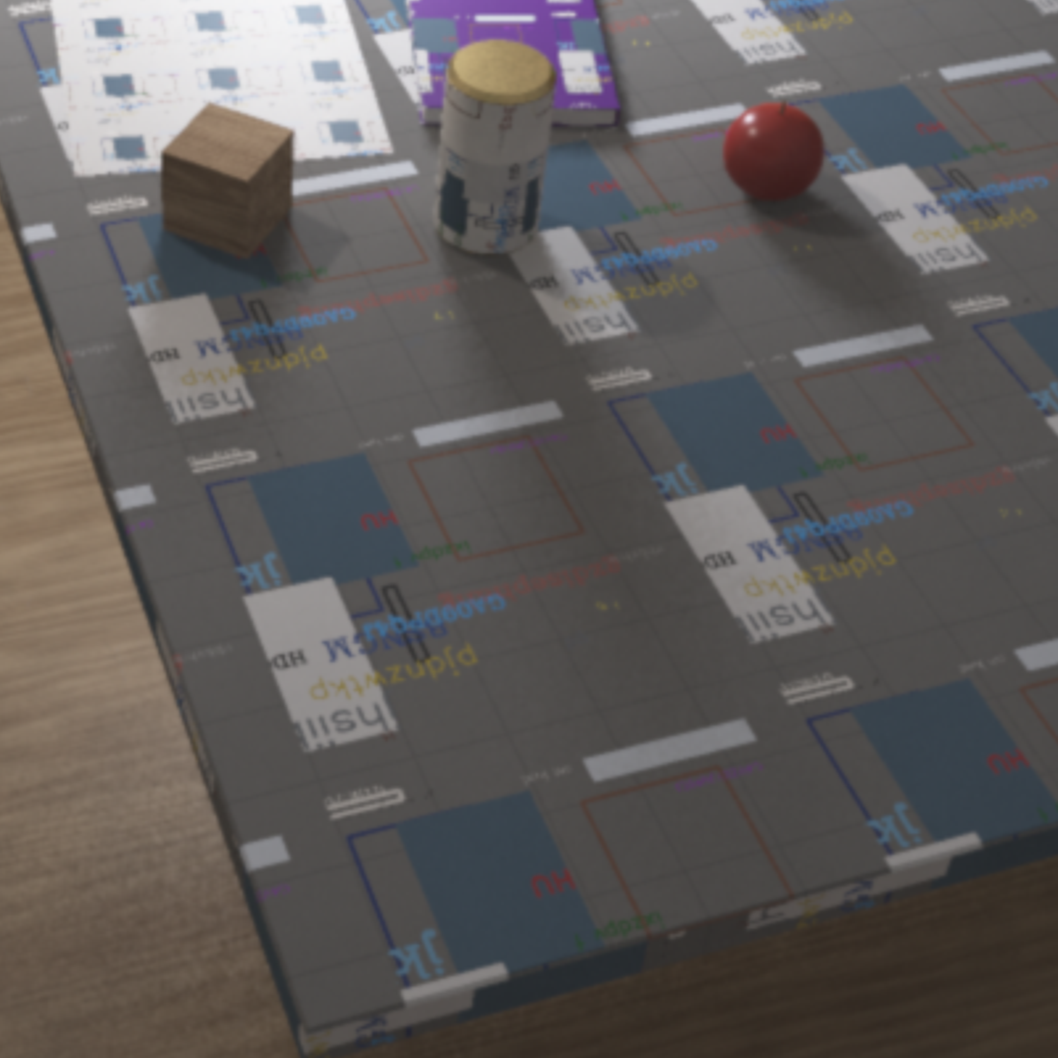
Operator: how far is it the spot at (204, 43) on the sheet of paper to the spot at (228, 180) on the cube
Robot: 0.24 m
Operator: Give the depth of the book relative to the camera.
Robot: 1.53 m
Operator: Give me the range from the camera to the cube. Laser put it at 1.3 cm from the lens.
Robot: I think there's been a mix-up: it looks like 1.3 m, not 1.3 cm.
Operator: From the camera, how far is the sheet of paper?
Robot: 1.51 m
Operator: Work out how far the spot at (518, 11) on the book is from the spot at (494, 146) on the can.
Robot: 0.27 m
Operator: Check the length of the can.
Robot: 0.13 m
